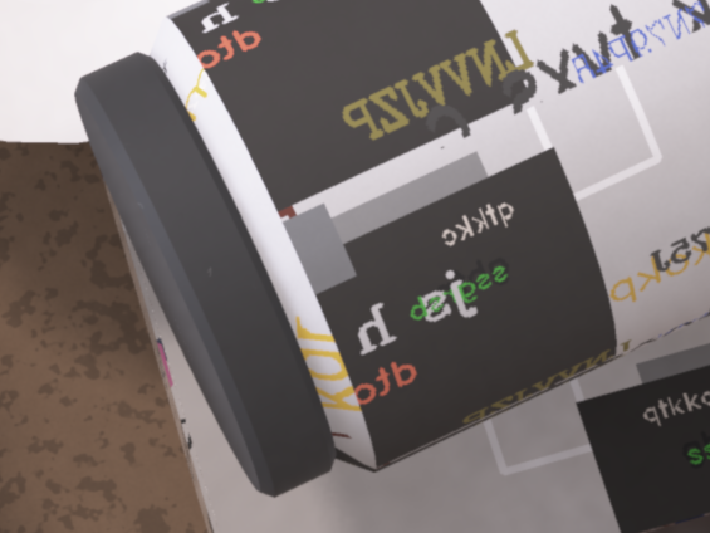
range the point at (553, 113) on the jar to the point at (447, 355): 2 inches.
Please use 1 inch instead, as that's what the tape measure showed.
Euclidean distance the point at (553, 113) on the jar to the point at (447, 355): 1 inch.
